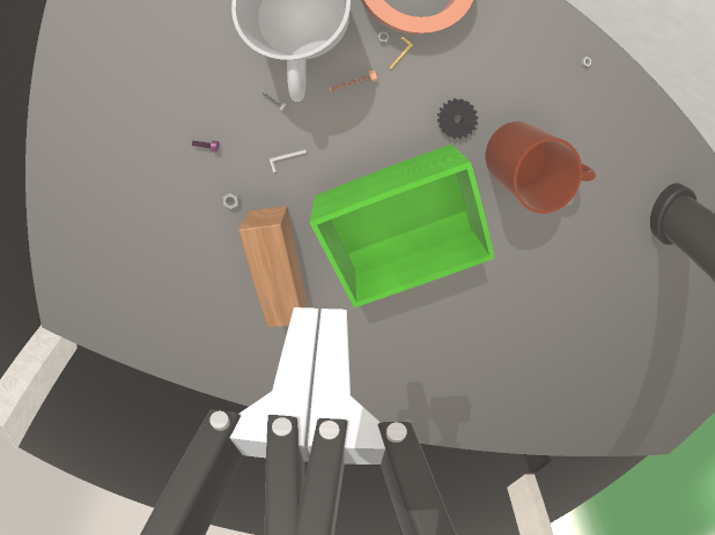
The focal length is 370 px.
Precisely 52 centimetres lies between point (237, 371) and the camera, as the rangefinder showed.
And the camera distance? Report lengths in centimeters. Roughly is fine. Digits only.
52
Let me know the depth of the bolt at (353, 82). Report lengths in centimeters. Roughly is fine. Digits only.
32
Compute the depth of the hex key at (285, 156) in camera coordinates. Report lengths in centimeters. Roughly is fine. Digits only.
35
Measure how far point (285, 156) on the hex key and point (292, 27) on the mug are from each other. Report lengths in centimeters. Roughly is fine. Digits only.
13
